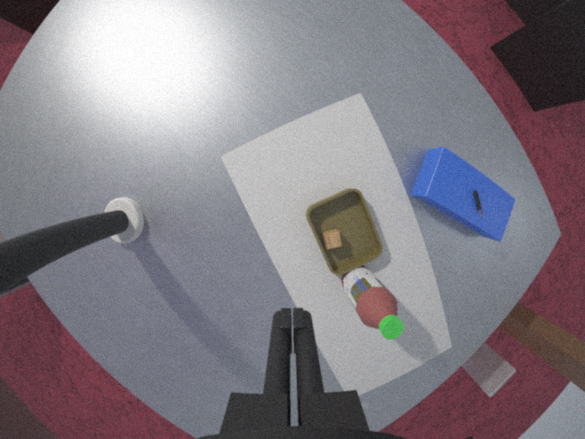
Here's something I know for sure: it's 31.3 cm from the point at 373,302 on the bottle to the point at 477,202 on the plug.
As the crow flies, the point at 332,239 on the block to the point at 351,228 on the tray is 5.5 cm.
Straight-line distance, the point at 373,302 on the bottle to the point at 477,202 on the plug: 31.3 cm.
